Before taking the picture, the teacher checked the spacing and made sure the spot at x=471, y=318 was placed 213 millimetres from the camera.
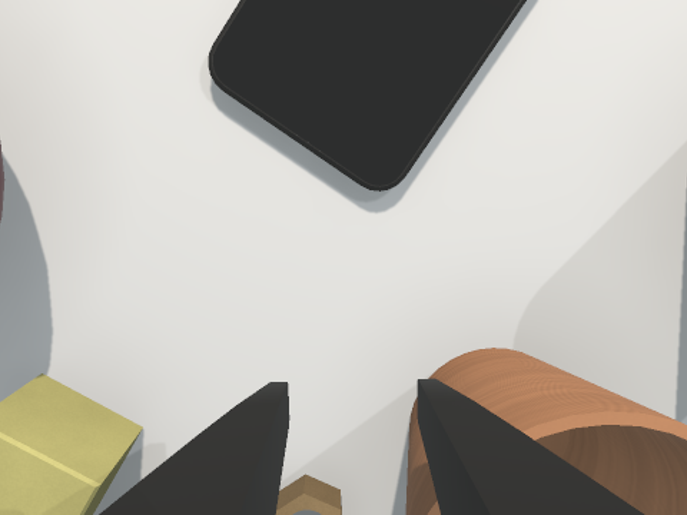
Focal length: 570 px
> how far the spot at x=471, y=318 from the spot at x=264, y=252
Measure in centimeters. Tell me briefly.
Straight line: 8 centimeters.
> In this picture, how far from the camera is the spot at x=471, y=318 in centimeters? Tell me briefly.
21.3 centimeters.
